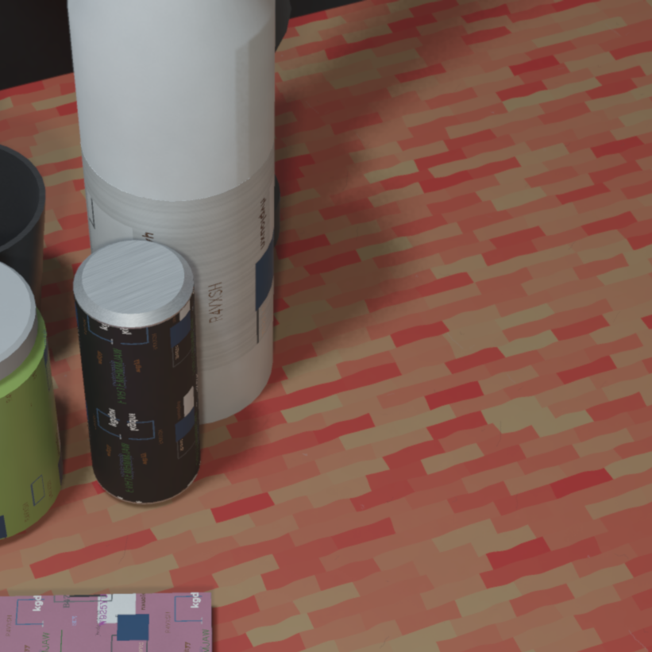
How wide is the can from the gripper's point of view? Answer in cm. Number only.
5
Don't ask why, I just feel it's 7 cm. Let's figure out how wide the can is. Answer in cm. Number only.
5
